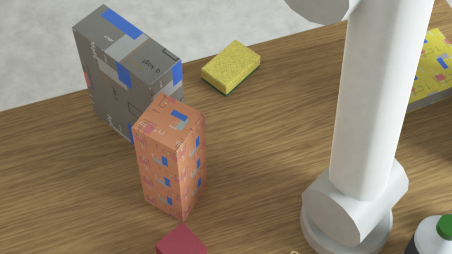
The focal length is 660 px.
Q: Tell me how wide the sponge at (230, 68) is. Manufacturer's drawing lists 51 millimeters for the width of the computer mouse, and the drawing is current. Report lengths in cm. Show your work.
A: Distance: about 111.1 cm
Edge pixels: (218, 54), (243, 81)
Size in pixels = sqrt((243 - 218)^2 + (81 - 54)^2) = 37 px
True size = distance * size in pixels / focal length = 111.1 * 37 / 660 = 6.2 cm
